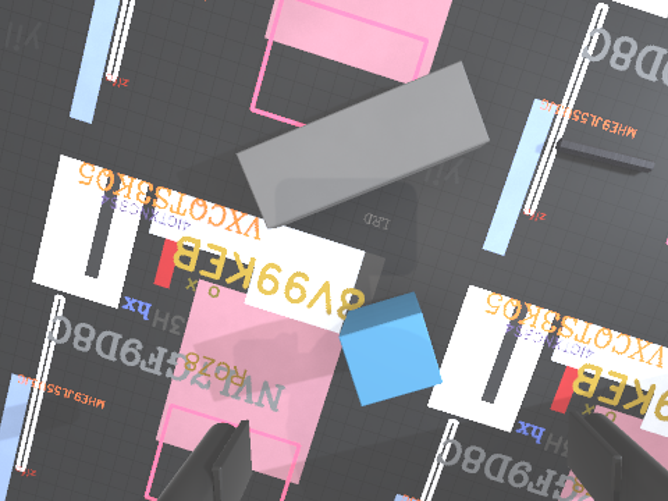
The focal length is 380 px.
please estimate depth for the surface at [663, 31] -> around 20.5 cm
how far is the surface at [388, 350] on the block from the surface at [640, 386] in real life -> around 18.1 cm
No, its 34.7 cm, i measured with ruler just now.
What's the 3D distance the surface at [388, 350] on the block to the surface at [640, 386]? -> 34.7 cm
